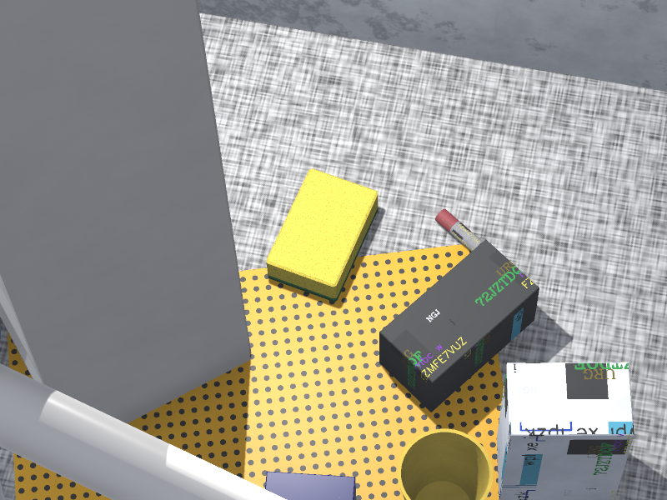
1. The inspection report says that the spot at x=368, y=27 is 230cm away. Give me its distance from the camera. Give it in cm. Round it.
230
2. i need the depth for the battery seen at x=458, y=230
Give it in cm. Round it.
203
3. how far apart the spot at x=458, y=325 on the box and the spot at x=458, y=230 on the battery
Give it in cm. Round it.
15
